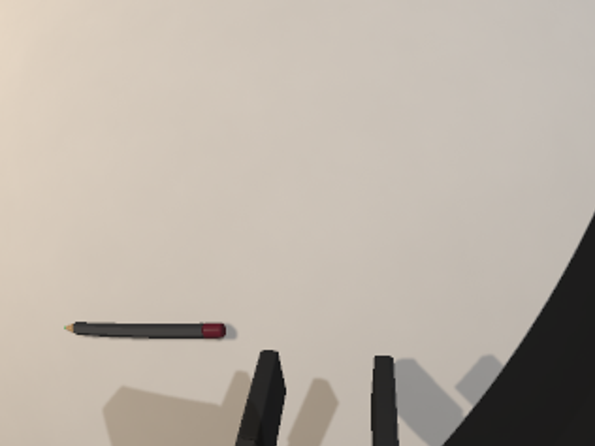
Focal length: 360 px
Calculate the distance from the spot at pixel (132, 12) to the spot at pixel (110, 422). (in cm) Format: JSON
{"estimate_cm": 28.1}
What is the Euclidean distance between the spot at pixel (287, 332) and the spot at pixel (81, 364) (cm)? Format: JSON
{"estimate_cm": 14.2}
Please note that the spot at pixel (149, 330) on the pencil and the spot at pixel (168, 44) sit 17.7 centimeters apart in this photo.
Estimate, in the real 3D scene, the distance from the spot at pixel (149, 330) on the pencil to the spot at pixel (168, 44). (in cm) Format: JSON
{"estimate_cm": 17.7}
